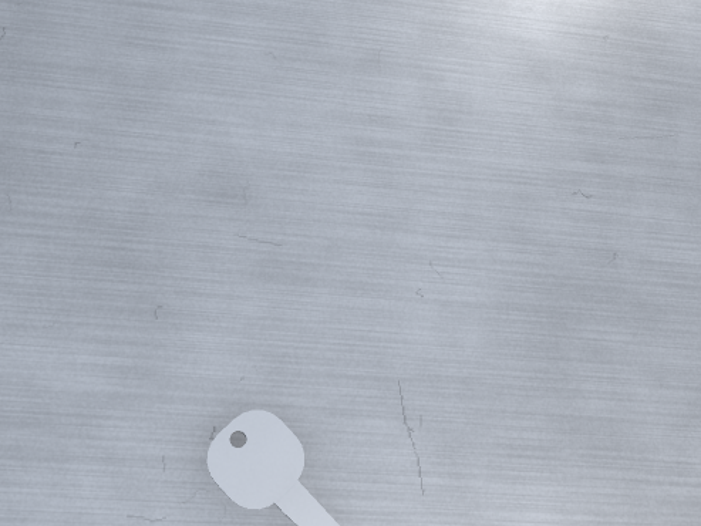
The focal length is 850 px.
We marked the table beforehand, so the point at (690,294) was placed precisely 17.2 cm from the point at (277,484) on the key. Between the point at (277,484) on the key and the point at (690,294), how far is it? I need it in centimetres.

17.2

